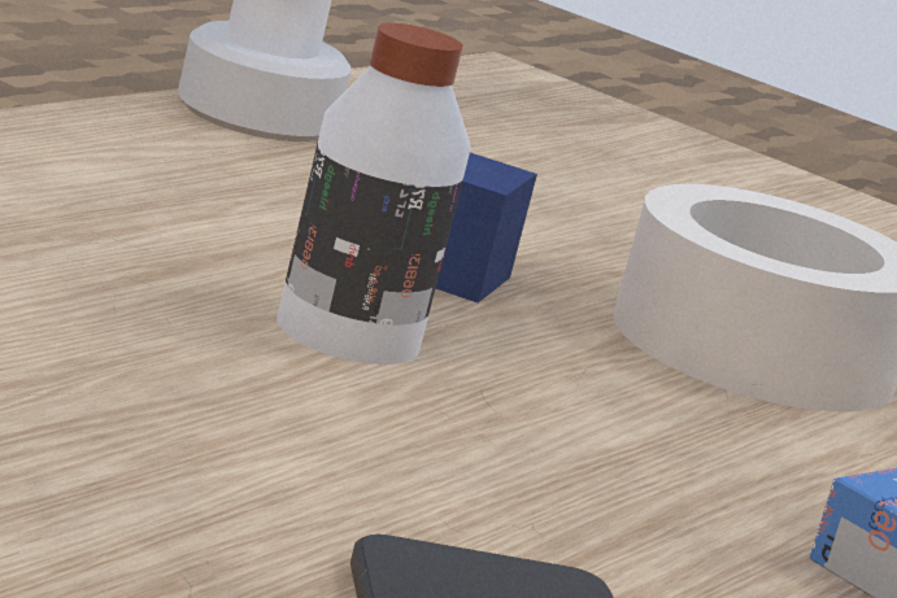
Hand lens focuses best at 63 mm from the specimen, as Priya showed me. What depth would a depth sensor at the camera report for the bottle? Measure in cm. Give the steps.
Real size ≈ 11.7 cm
Edge pixels: (341, 357), (423, 27)
Size in the image = √((423 − 341)² + (357 − 27)²) = 340 px
Focal length ≈ 2450 px
Distance = focal length × real size ÷ size in the image = 2450 × 11.7 ÷ 340 = 84.3 cm
